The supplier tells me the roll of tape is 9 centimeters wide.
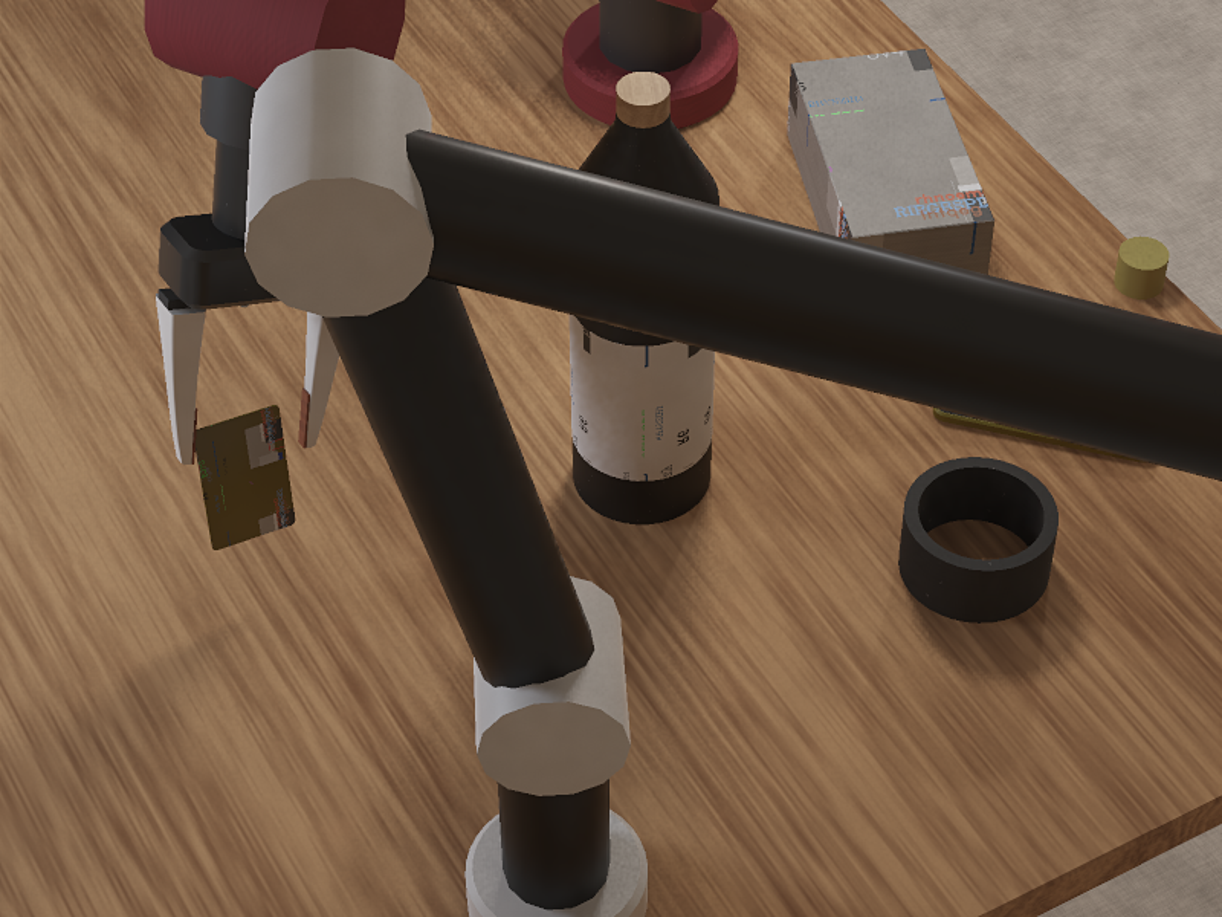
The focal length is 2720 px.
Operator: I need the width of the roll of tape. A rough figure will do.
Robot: 9 centimeters
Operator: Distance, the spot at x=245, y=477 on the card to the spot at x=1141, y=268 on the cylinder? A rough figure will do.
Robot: 62 centimeters
